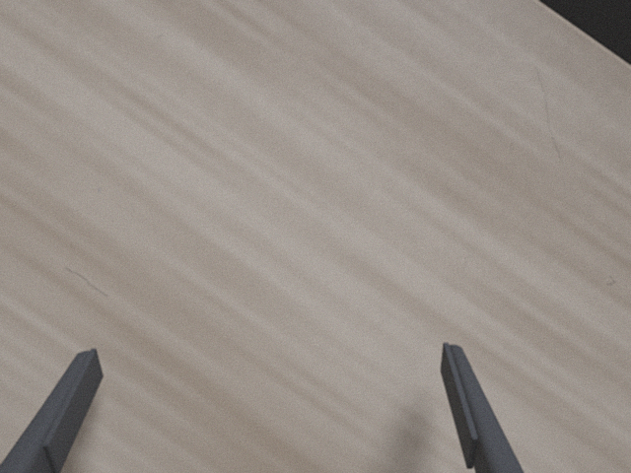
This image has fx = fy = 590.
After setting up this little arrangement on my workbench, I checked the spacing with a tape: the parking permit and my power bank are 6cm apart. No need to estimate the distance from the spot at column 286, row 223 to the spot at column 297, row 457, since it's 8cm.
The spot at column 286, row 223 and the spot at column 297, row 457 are 8cm apart.
